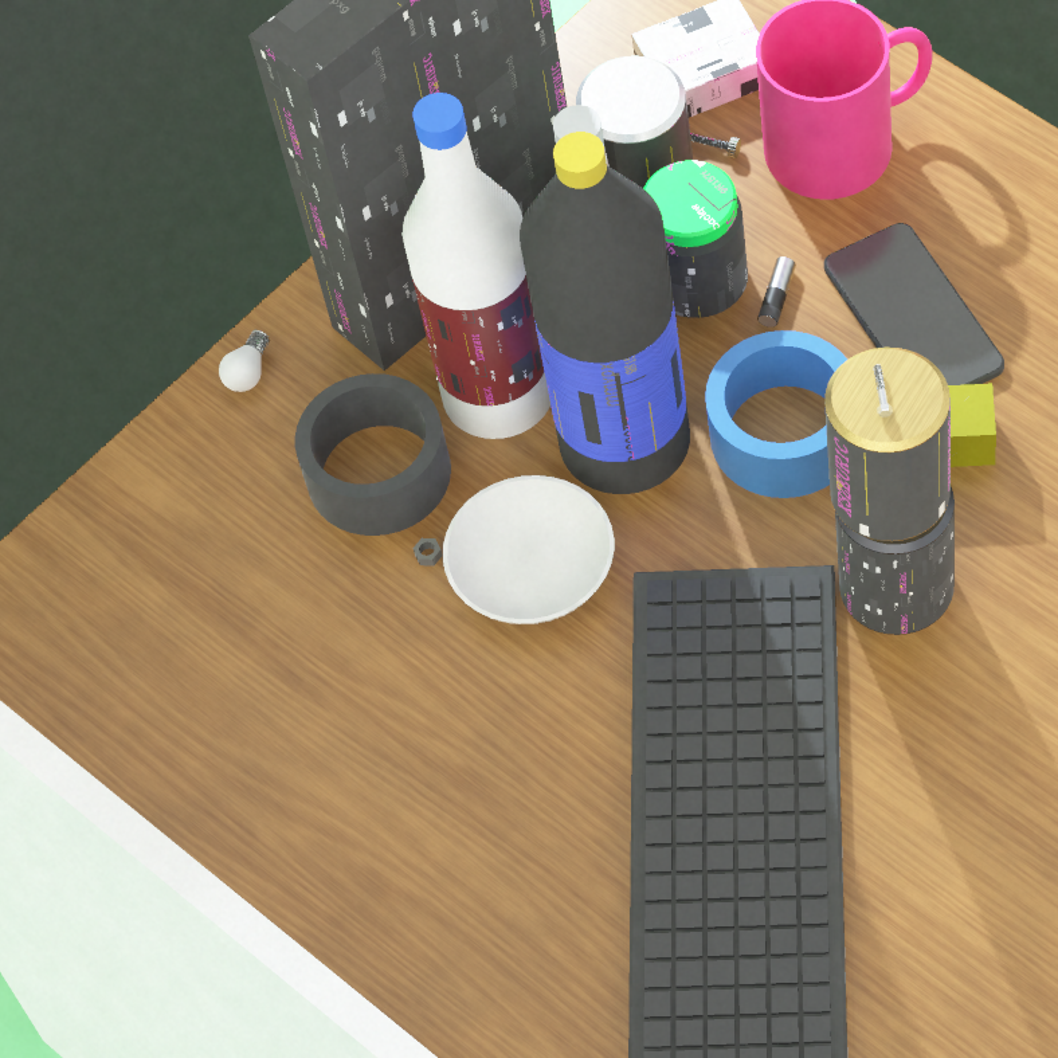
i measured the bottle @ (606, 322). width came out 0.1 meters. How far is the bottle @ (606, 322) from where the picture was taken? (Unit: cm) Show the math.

Physical span = 10.0 cm (as stated)
Opposite edges: (536, 322), (673, 302)
Span in pixels = sqrt((673 - 536)^2 + (322 - 302)^2) = 138 px
Focal length ≈ 3270 px
Distance = focal length * physical span / span in pixels = 3270 * 10.0 / 138 = 237.0 cm
